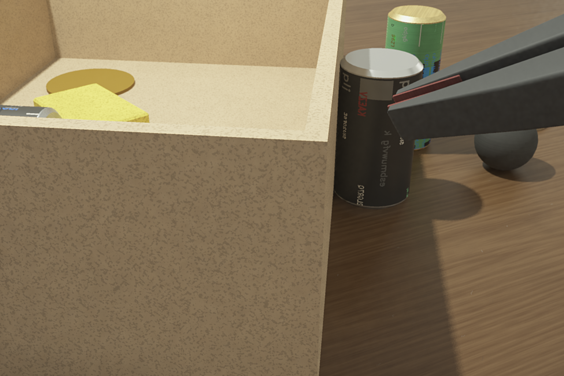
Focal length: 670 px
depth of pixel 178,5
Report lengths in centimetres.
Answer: Approximately 85.6 centimetres.
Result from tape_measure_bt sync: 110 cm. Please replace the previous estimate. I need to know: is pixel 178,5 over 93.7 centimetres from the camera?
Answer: yep
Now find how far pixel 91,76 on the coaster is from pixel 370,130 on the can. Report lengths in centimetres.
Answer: I get 56.9 centimetres.
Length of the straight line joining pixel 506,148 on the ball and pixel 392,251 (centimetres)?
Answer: It comes to 21.5 centimetres.
